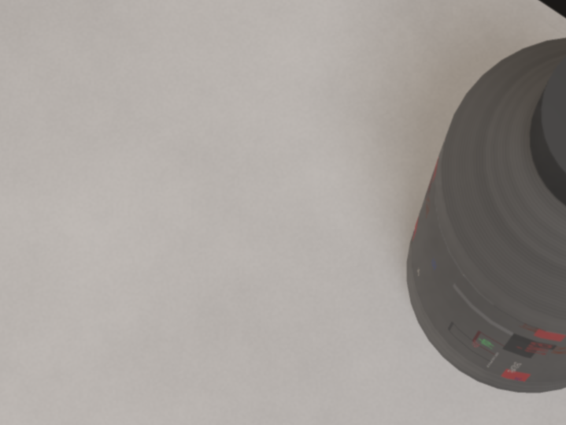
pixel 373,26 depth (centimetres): 40
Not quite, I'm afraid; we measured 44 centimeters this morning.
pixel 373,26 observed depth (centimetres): 44
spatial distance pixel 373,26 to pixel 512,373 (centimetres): 11
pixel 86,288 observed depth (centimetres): 42
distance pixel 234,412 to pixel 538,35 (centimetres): 13
